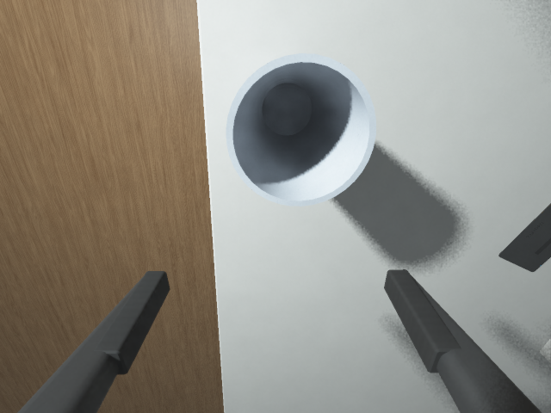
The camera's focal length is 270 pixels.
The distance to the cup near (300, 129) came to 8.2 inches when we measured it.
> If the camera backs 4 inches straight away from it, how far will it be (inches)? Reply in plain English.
That comes to 12.2 inches.
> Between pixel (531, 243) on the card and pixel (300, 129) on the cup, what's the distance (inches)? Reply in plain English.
Going straight from pixel (531, 243) on the card to pixel (300, 129) on the cup covers 10.1 inches.
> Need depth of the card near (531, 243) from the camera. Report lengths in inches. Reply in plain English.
Seen from the camera, the card near (531, 243) lies at a depth of 10.4 inches.
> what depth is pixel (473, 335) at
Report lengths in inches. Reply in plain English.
The z-distance from the camera to pixel (473, 335) is 12.7 inches.
